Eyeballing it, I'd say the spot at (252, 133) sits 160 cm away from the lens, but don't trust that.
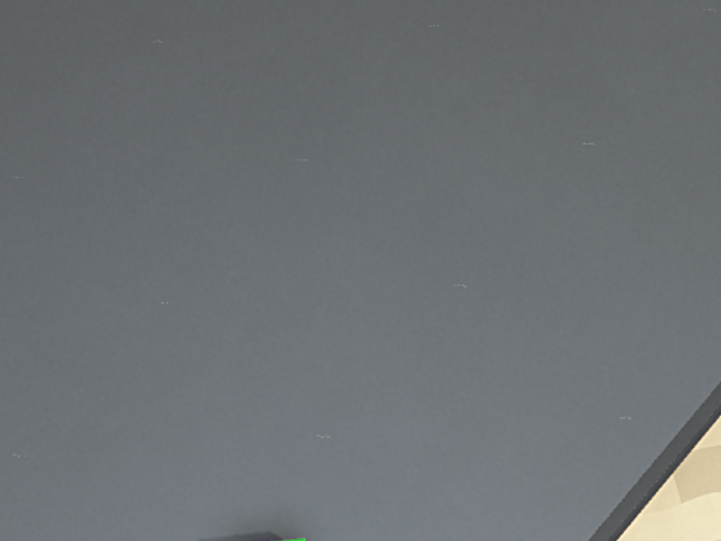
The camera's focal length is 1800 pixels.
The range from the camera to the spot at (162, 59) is 55 cm.
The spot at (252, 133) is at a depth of 54 cm.
